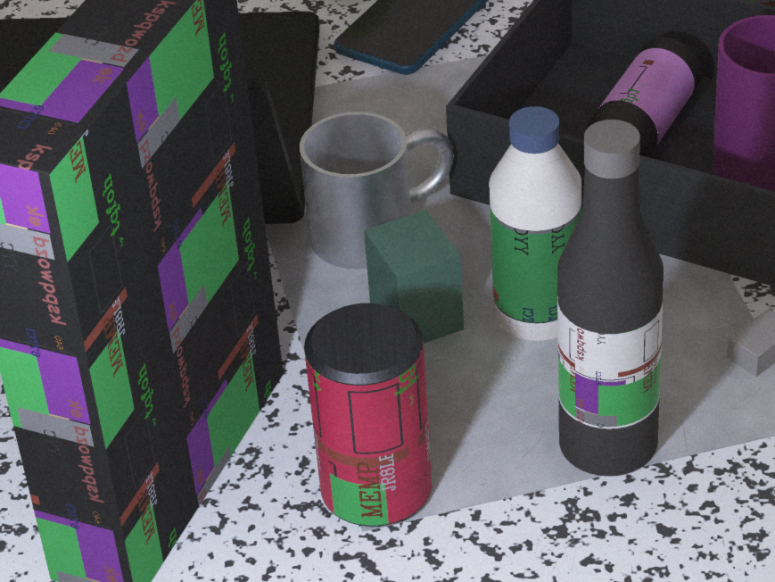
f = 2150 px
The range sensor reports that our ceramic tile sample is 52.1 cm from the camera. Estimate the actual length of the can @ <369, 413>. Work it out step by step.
Depth ≈ 122.5 cm
Endpoints: (360, 304), (377, 525)
Size in the image = √((377 - 360)² + (525 - 304)²) = 222 px
Actual size = depth · size in the image / focal length = 122.5 · 222 / 2150 = 12.6 cm
